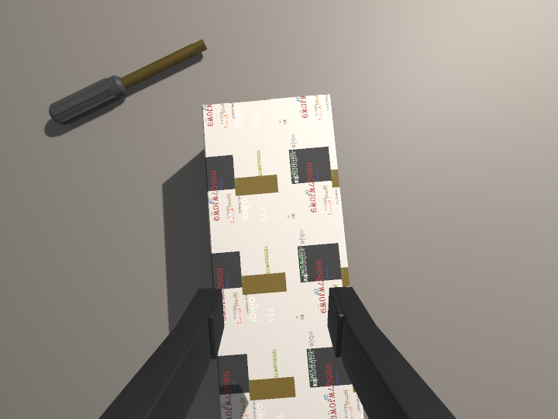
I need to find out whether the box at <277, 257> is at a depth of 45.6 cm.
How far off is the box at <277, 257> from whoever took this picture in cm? That's 19 cm.
